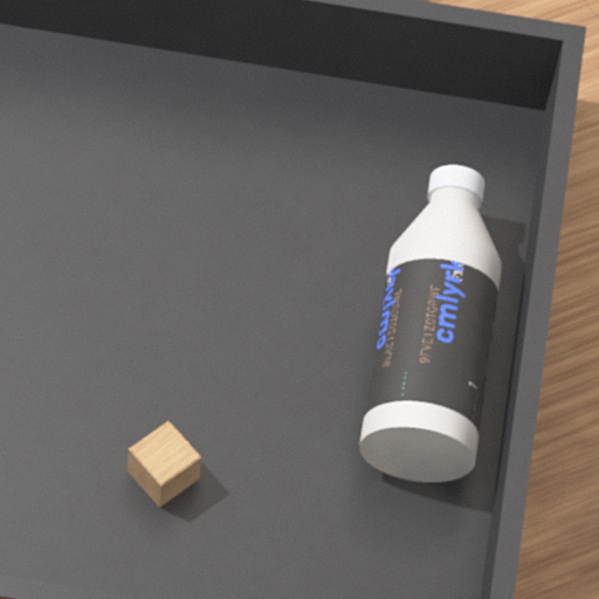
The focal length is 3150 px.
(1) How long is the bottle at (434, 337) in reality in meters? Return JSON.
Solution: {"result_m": 0.18}
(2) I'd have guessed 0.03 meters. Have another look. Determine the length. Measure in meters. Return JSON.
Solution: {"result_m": 0.18}
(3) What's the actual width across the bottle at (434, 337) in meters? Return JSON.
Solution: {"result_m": 0.06}
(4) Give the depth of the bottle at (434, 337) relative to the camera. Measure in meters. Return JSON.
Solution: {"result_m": 1.66}
